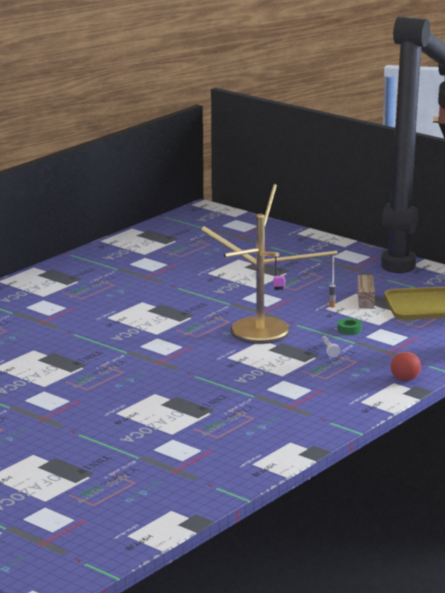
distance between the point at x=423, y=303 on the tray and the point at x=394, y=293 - 0.09 meters
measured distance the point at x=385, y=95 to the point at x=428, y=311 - 1.55 meters
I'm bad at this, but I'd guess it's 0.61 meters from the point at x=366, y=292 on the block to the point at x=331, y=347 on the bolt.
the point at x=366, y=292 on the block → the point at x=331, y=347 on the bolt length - 0.29 meters
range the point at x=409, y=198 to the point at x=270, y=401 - 0.85 meters
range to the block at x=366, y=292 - 4.24 meters
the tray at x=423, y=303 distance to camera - 4.28 meters
